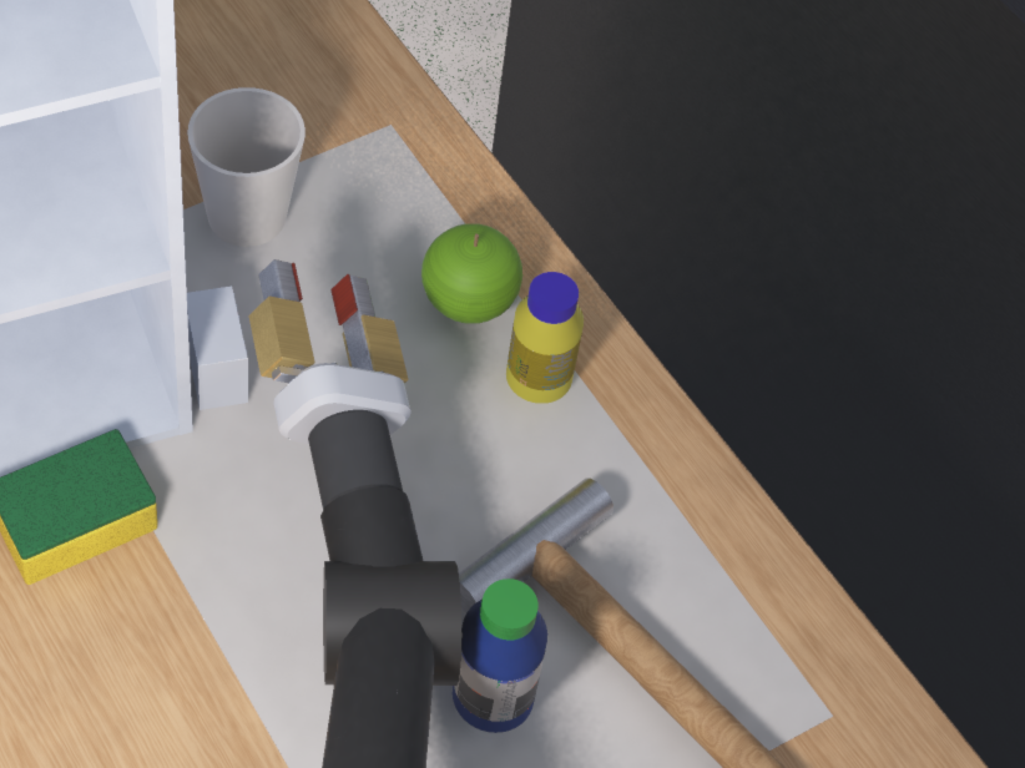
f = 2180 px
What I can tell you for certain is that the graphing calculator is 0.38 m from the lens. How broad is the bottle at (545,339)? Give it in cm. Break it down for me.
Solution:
Distance from the camera ≈ 133.6 cm
Edge pixels: (513, 332), (579, 343)
Apparent size = √((579 − 513)² + (343 − 332)²) = 67 px
Actual size = distance from the camera × apparent size ÷ focal length = 133.6 × 67 ÷ 2180 = 4.1 cm
